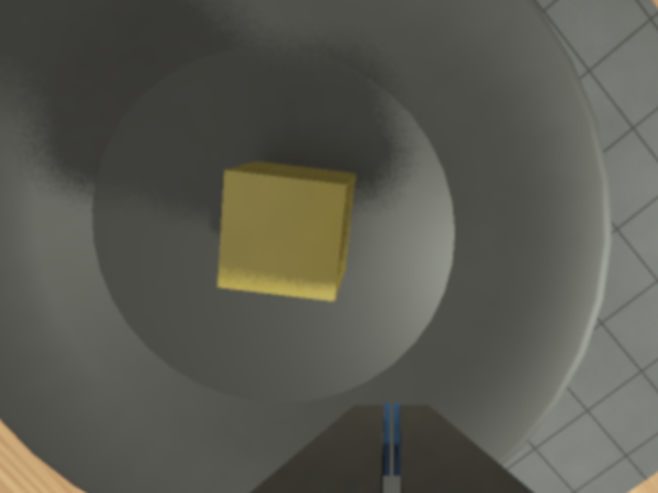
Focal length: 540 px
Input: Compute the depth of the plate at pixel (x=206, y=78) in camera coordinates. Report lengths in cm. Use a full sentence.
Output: Measured from the camera, the plate at pixel (x=206, y=78) is 19.8 cm away.
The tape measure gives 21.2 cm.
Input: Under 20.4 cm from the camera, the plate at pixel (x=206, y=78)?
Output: No
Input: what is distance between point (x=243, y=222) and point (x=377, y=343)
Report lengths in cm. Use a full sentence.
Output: The direct distance between point (x=243, y=222) and point (x=377, y=343) works out to 8.2 cm.
